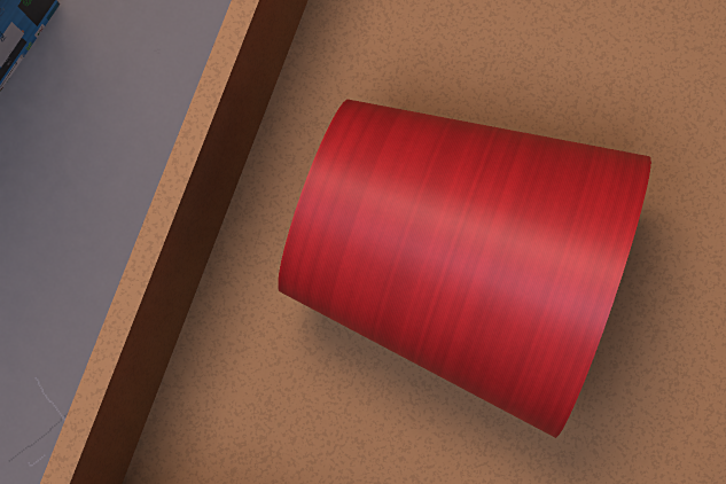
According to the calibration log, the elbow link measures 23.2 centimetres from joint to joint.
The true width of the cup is 9.1 centimetres.
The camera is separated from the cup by 39.3 centimetres.
